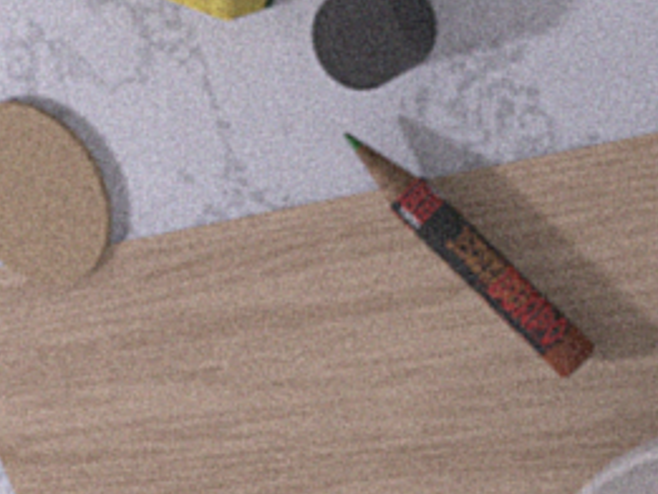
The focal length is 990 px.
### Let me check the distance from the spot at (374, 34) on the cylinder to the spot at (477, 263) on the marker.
9.3 cm.

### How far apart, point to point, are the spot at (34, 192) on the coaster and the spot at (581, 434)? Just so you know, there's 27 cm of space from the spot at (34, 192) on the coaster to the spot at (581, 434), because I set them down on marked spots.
27 cm.

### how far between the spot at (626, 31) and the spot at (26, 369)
35.5 cm.

